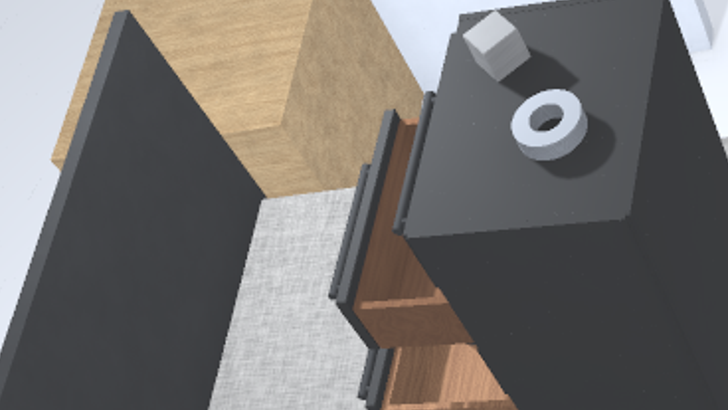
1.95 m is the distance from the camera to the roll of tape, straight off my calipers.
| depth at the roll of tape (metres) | 1.95 |
